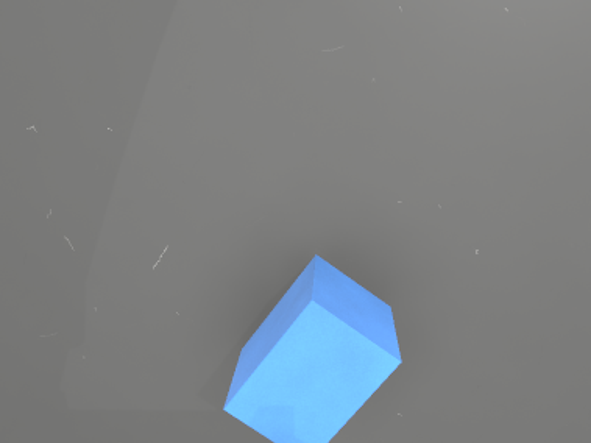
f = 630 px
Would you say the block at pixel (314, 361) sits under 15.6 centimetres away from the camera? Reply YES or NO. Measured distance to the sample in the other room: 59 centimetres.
NO.
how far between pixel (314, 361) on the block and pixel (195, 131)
About 10 centimetres, straight-line.
